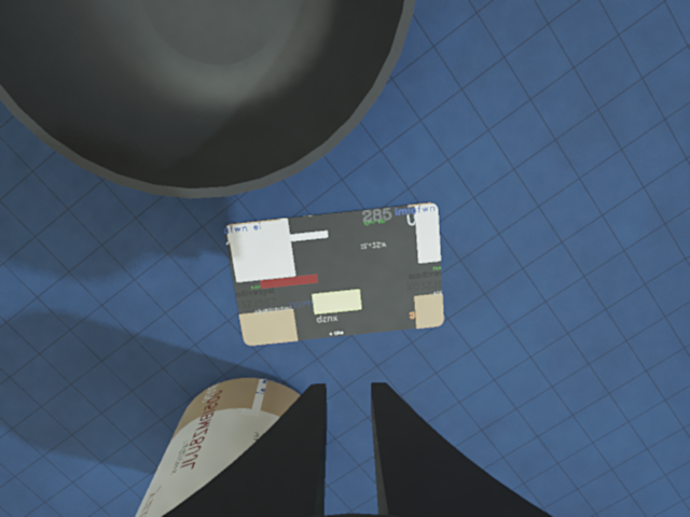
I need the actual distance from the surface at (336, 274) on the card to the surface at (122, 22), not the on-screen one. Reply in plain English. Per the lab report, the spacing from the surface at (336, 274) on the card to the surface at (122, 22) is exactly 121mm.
No need to estimate: it's 121mm.

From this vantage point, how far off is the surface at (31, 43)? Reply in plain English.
It's 167mm away.

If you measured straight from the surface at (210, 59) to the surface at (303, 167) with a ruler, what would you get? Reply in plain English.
I get 65mm.

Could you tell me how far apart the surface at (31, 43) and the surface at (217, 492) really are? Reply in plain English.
I get 150mm.

